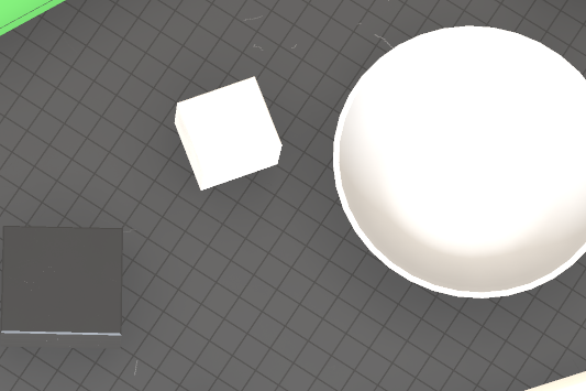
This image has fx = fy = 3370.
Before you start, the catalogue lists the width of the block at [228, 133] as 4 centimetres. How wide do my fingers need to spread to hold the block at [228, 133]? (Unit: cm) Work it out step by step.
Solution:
Actual span ~ 4.0 cm (your figure)
So the width is 4.0 cm.
